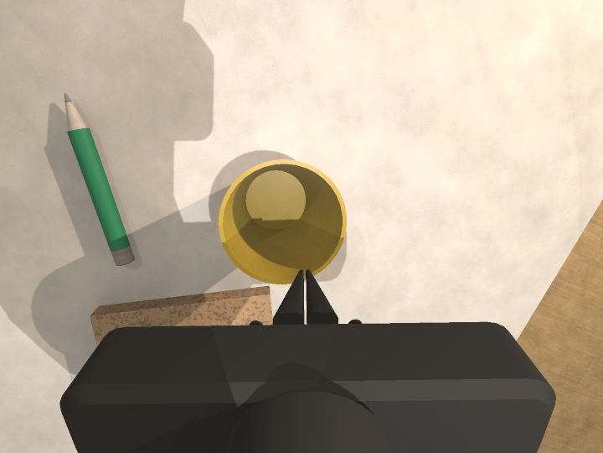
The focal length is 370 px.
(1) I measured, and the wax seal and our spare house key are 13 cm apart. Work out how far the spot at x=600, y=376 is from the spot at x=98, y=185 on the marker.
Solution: ~201.3 cm
